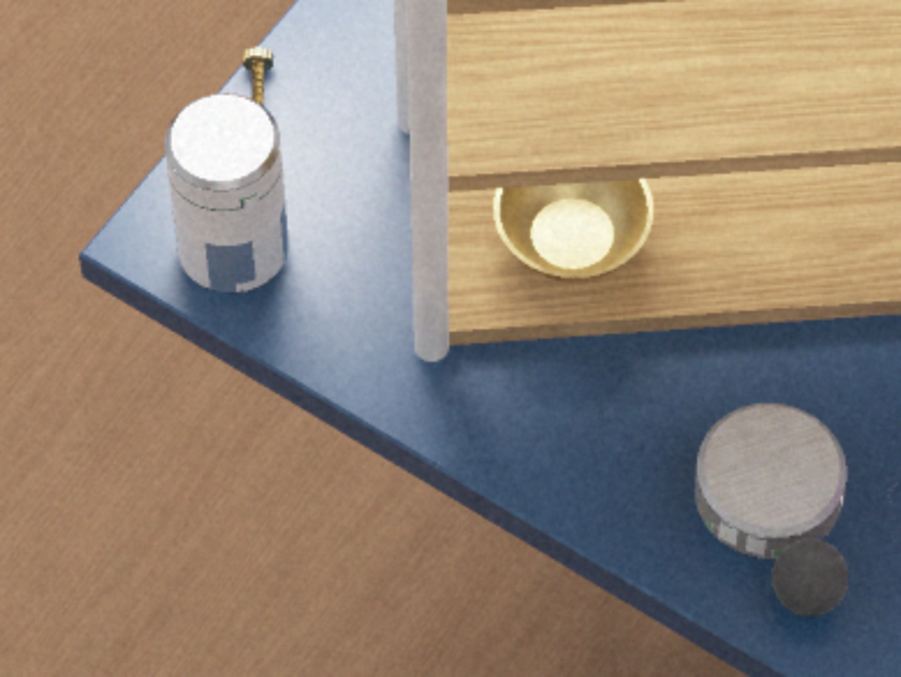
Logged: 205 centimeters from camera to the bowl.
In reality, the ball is 4 centimeters wide.
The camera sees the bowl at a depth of 205 centimeters.
